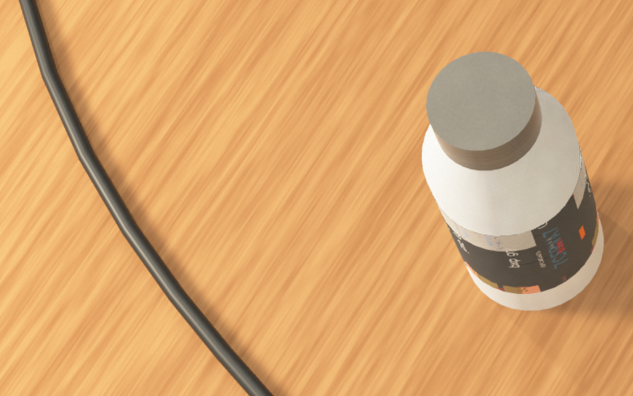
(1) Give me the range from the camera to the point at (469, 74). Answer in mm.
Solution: 514 millimetres.
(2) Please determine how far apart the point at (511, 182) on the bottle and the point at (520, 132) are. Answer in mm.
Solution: 21 millimetres.
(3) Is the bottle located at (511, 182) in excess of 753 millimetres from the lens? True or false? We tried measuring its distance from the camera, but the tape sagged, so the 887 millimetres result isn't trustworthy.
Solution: False.
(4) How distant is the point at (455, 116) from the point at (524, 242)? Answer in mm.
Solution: 53 millimetres.
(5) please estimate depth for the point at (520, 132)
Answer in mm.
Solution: 504 millimetres.
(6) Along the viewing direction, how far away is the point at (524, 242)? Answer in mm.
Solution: 543 millimetres.
